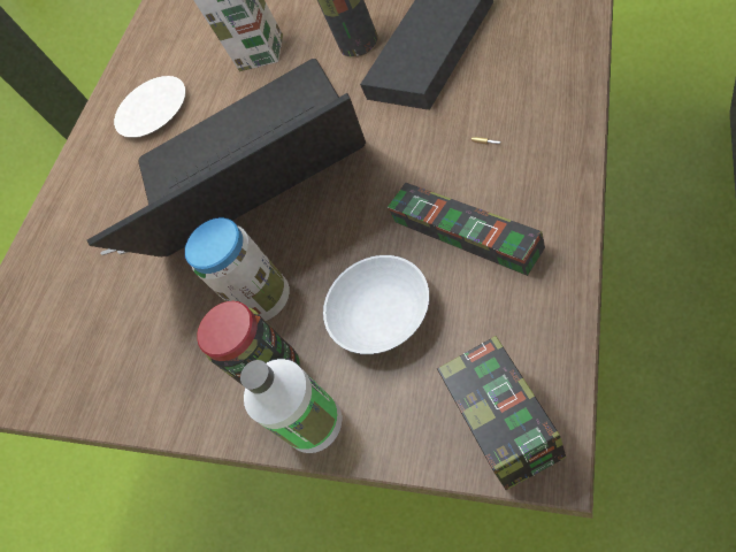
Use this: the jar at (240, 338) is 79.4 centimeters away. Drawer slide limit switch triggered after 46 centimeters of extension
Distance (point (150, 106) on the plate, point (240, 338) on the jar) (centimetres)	77.1
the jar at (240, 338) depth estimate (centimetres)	79.4
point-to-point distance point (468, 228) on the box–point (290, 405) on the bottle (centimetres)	34.5
